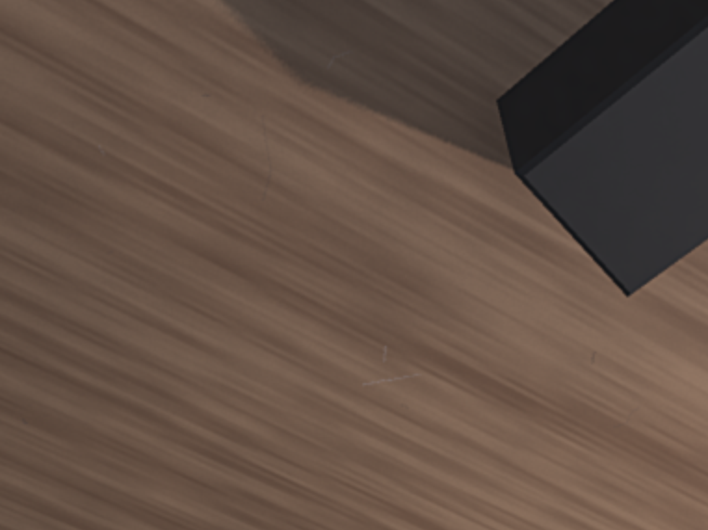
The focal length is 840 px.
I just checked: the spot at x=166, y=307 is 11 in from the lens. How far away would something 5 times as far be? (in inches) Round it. 55
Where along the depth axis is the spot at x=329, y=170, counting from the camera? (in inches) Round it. 10
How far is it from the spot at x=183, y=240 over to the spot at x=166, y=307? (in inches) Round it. 1
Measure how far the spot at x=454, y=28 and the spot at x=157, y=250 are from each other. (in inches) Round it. 5
